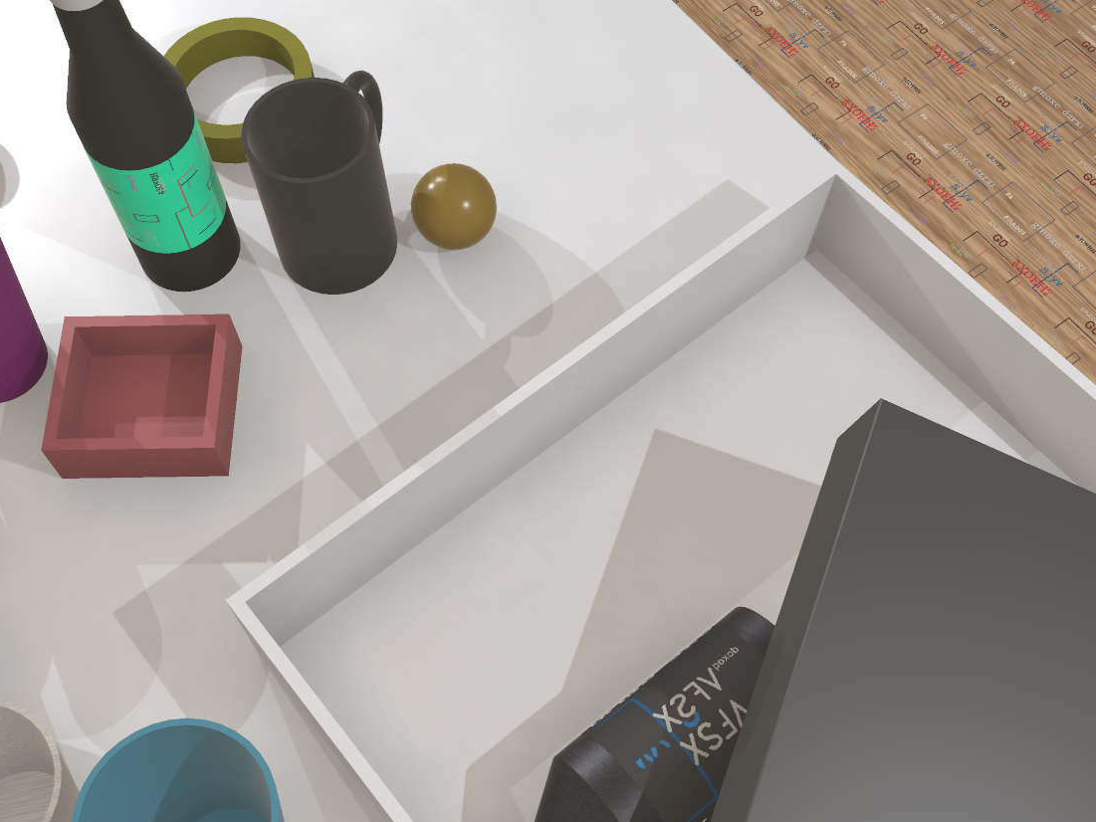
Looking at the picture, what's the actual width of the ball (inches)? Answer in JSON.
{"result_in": 1.9}
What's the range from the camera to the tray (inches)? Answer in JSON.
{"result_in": 31.8}
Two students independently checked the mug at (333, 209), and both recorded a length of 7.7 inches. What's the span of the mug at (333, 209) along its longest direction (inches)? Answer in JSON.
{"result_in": 7.7}
